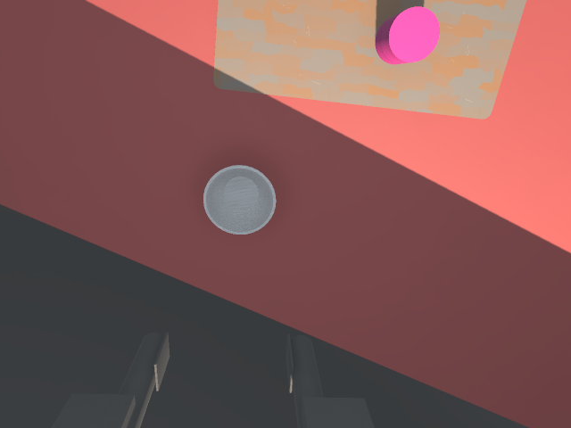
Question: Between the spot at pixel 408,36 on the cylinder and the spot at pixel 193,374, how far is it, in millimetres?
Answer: 510mm

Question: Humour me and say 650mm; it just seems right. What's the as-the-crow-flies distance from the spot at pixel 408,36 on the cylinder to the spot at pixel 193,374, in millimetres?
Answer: 510mm

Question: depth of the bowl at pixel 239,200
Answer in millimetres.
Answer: 432mm

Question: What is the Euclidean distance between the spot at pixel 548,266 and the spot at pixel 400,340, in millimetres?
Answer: 209mm

